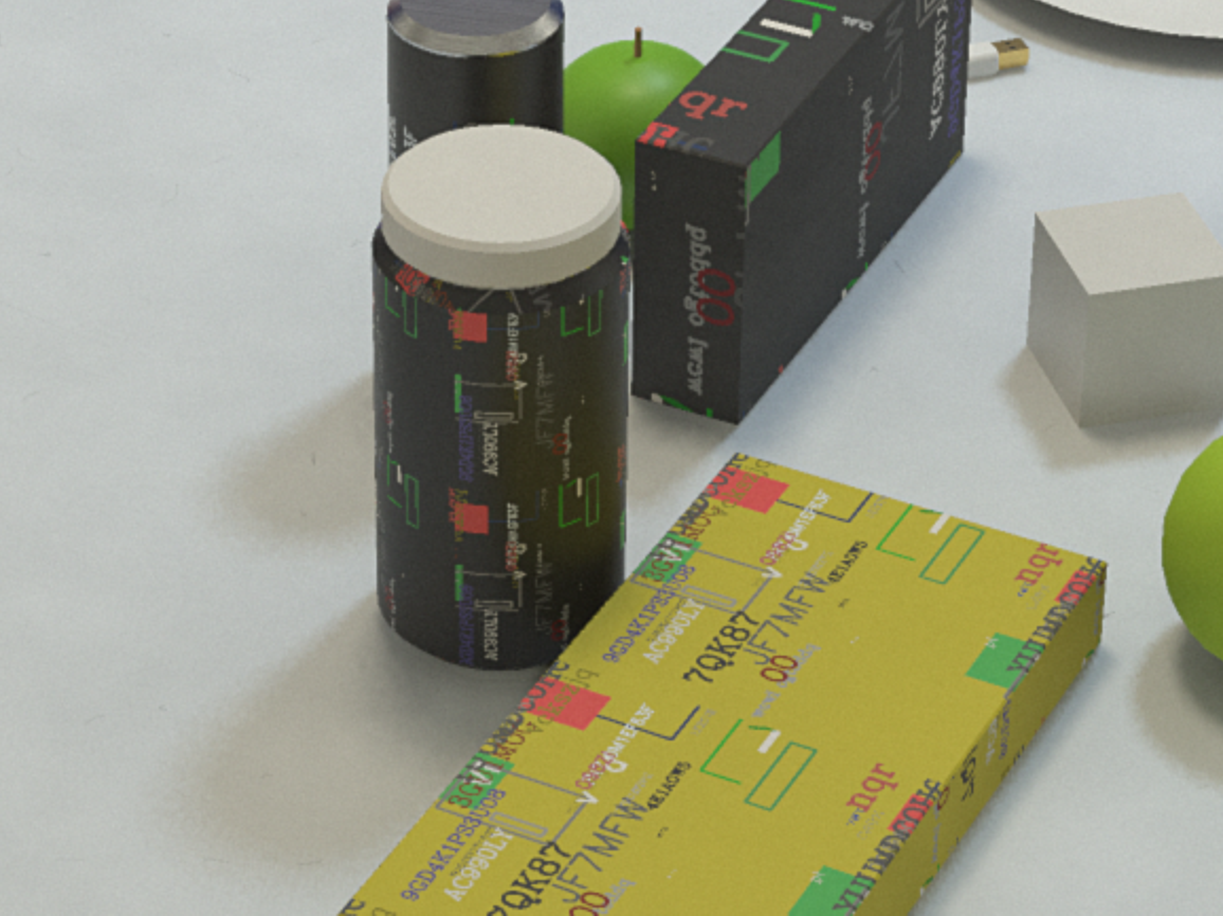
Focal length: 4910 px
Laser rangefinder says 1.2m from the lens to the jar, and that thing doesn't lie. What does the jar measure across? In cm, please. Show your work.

Depth = 120.0 cm (from the question)
Endpoints: (375, 397), (627, 397)
Size in pixels = 627 − 375 = 252 px
Physical size = depth × size in pixels ÷ focal length = 120.0 × 252 ÷ 4910 = 6.2 cm
